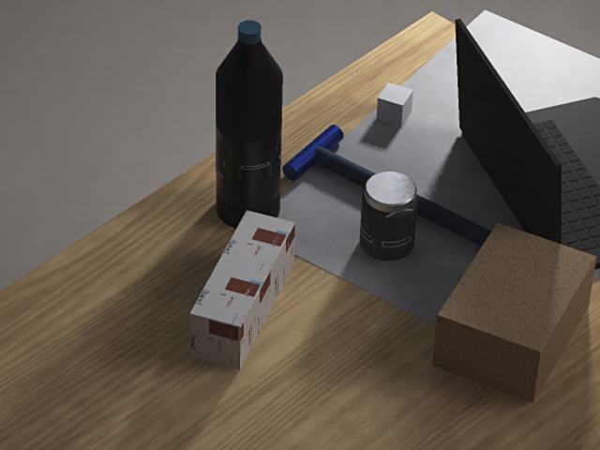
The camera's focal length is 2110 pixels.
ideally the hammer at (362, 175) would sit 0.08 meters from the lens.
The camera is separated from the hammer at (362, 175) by 2.92 meters.
